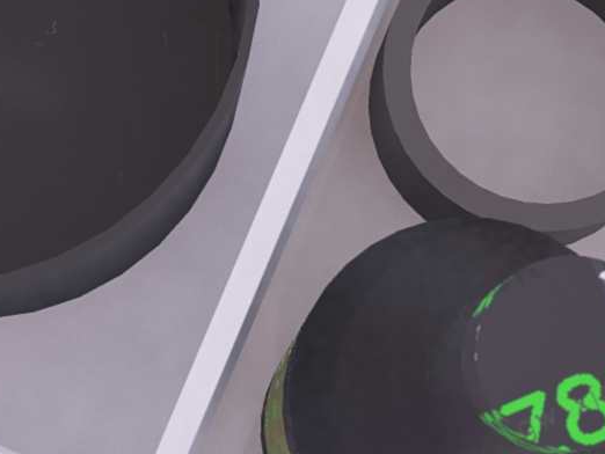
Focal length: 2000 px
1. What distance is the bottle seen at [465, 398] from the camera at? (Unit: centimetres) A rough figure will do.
approx. 33 cm
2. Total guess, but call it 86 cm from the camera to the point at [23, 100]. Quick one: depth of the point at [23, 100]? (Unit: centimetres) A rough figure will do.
approx. 61 cm
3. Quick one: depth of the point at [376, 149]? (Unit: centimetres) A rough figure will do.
approx. 62 cm
